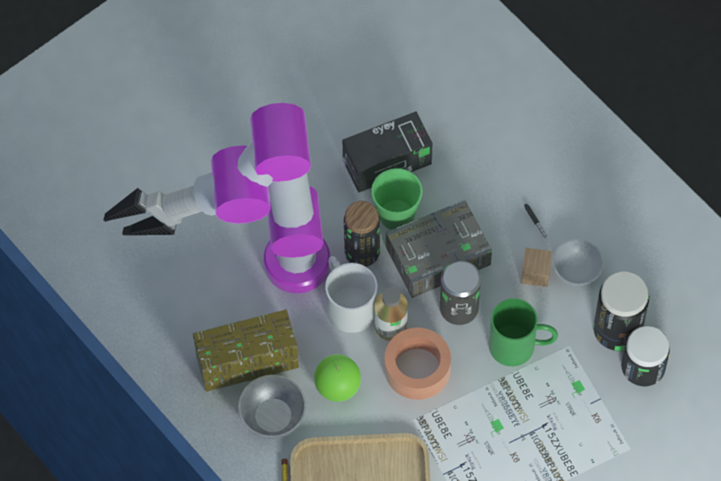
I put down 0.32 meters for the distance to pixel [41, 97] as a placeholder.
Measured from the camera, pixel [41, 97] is 4.68 meters away.
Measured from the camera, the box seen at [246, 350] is 4.36 meters away.
